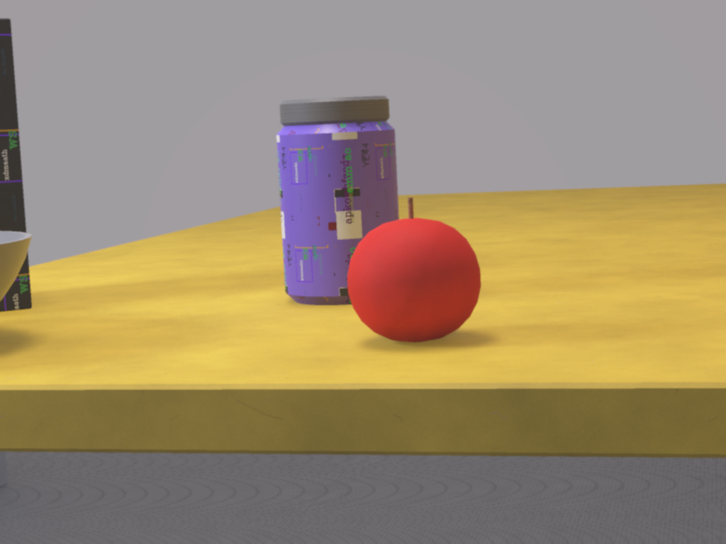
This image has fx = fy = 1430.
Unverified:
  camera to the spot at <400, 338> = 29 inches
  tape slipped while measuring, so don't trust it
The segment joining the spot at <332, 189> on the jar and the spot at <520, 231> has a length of 19.5 inches.
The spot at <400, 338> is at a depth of 26.6 inches.
